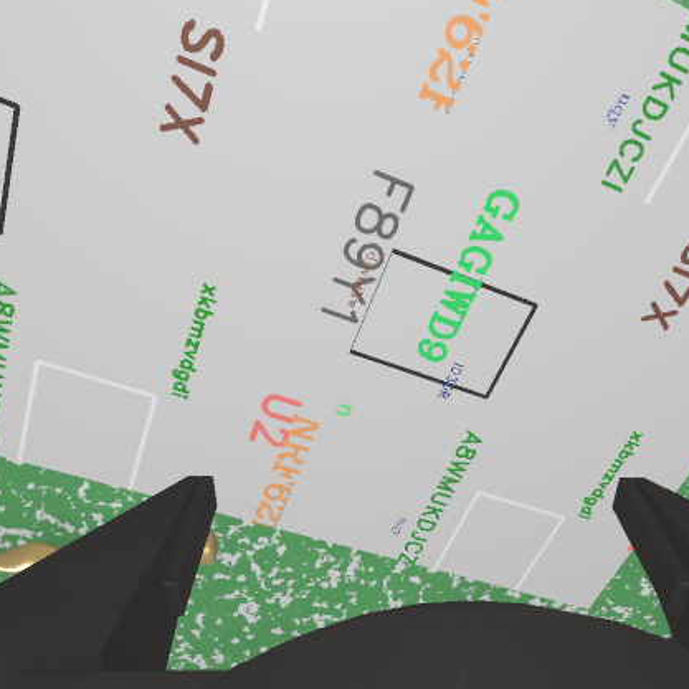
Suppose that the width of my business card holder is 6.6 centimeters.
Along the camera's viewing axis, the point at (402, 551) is 25.4 centimeters out.
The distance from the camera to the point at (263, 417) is 22.7 centimeters.
